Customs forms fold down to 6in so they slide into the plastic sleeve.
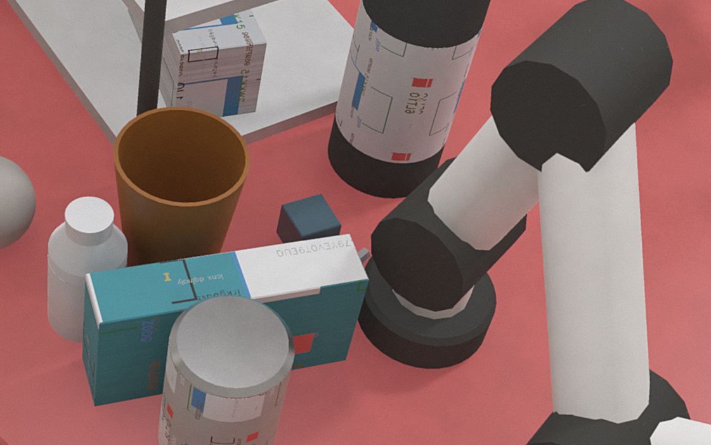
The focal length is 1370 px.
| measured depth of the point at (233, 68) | 40.3in |
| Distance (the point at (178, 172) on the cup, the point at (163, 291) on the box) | 5.2in |
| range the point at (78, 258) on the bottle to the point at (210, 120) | 5.2in |
